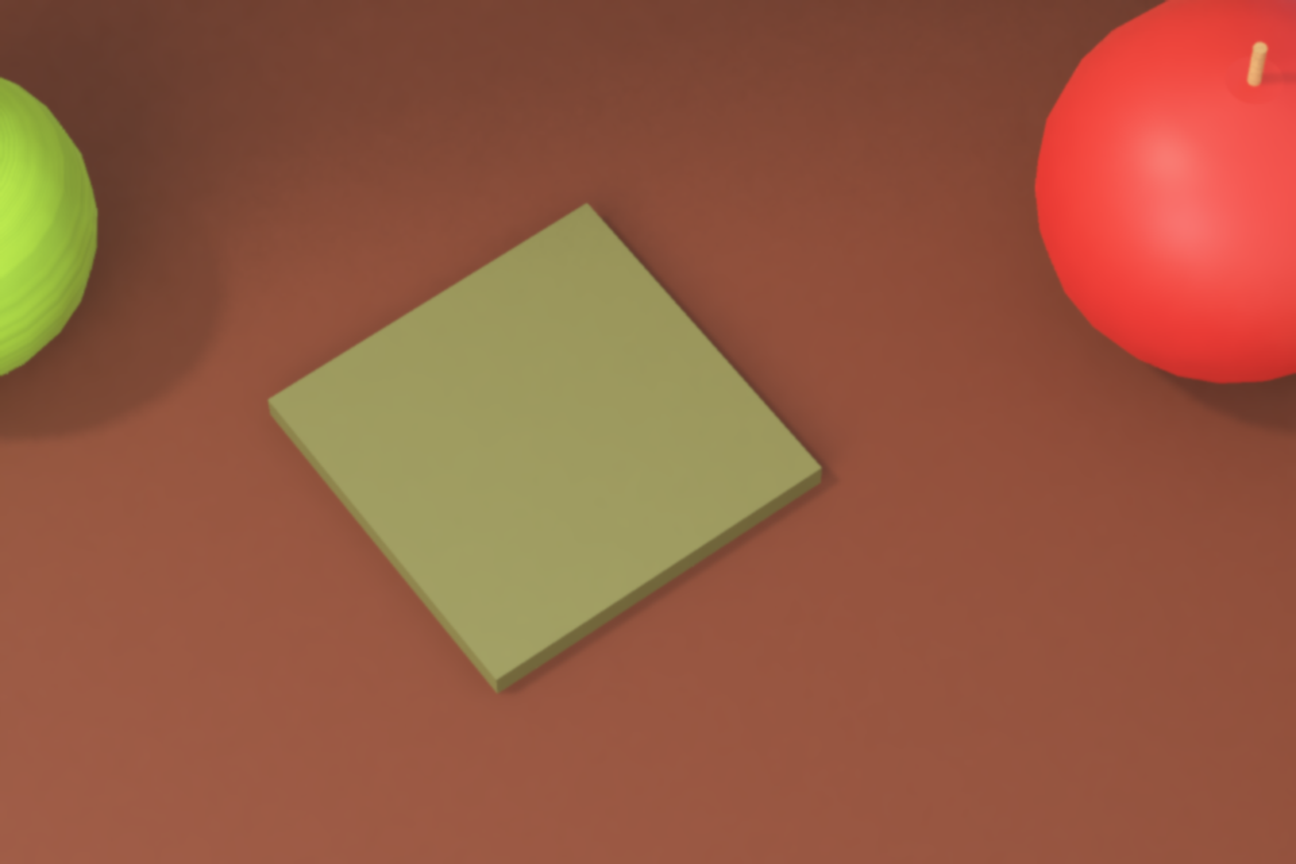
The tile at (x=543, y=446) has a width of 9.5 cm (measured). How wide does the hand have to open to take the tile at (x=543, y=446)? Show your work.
Physical size = 9.5 cm (given)
So the width is 9.5 cm.
